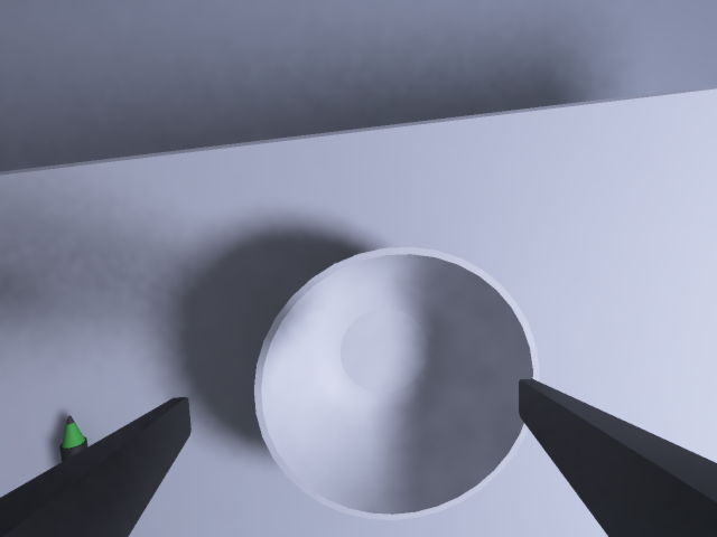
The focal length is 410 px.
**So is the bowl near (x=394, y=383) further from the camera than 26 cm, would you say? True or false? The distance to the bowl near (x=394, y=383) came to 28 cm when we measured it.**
true

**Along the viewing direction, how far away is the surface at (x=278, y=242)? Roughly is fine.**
26 cm

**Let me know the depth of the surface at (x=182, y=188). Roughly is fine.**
25 cm

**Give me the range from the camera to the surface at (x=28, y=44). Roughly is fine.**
93 cm

